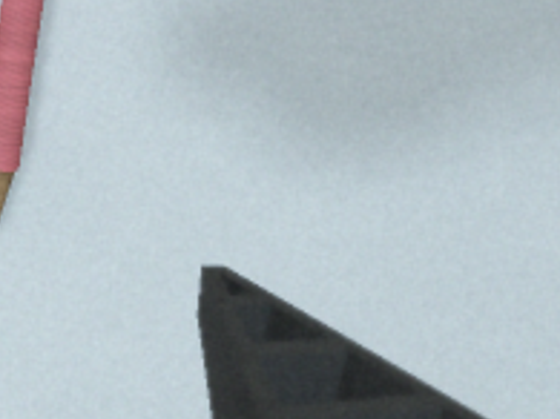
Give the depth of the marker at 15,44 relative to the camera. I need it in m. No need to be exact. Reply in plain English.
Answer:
Estimated at 0.19 metres.
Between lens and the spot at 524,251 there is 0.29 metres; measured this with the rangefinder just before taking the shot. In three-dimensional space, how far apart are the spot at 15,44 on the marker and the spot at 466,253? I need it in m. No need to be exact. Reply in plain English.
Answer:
0.19 metres
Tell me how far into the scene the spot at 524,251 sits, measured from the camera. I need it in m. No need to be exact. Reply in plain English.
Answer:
I'll go with the given 0.29 metres.
